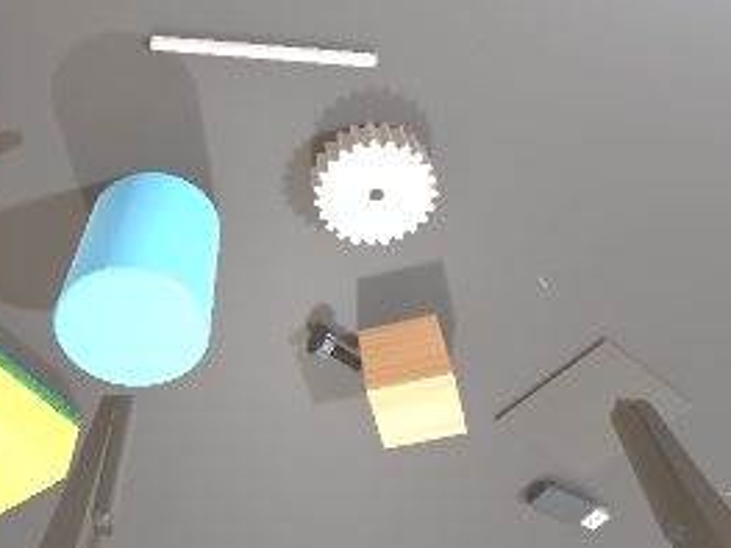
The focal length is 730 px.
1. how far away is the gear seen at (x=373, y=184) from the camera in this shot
27 centimeters
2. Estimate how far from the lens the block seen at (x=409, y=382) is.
31 centimeters
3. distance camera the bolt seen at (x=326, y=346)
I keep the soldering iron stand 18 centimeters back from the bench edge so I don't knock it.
32 centimeters
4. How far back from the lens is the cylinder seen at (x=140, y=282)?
23 centimeters
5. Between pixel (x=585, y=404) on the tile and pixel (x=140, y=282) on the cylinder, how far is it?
23 centimeters
